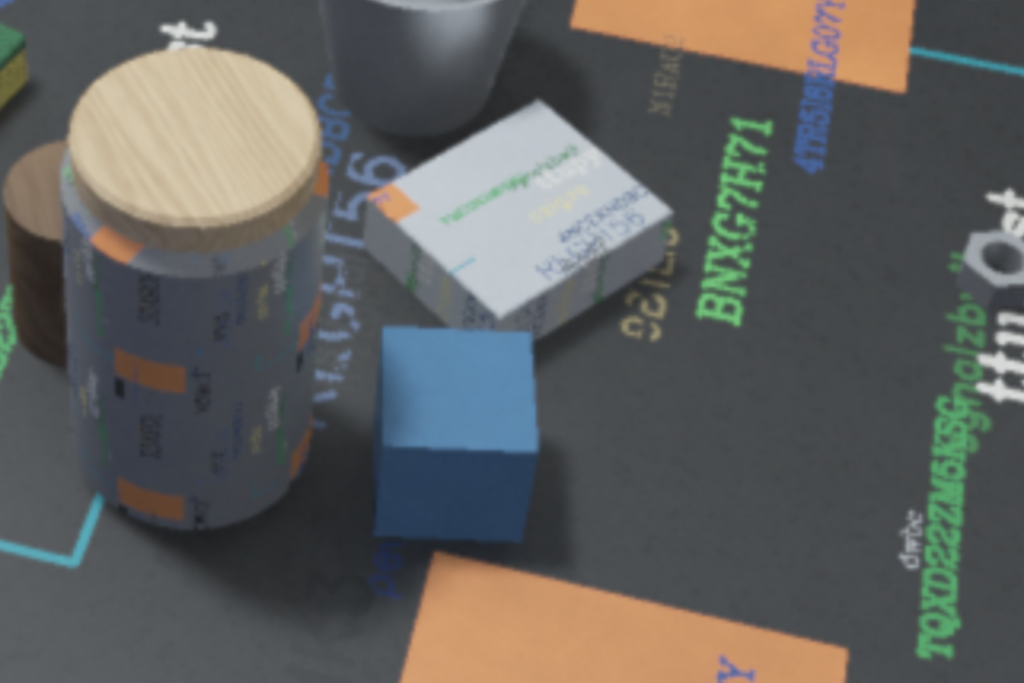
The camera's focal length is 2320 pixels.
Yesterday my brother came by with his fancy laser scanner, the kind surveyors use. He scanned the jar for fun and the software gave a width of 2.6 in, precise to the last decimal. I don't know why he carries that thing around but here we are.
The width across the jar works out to 2.6 in.
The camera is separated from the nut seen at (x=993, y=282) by 28 in.
